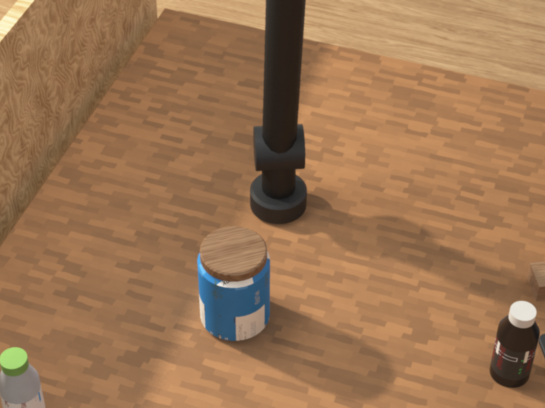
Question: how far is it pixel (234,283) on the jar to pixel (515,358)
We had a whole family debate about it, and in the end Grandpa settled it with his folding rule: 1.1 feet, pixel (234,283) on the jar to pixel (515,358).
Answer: 1.1 feet

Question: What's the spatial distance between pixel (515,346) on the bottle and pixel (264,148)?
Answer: Around 1.3 feet

